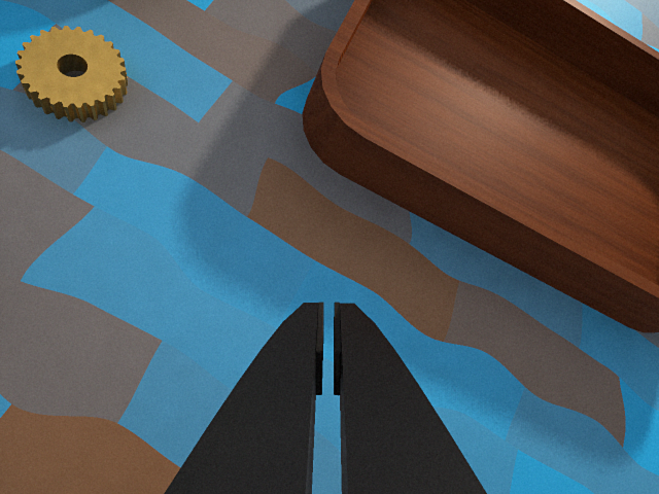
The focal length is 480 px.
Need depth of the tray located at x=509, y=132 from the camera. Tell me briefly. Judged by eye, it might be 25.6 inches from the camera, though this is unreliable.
The depth is 12.2 inches.
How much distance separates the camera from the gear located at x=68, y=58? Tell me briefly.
It's roughly 9 inches from the lens.
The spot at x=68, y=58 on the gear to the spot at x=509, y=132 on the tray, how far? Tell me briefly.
10 inches or so.
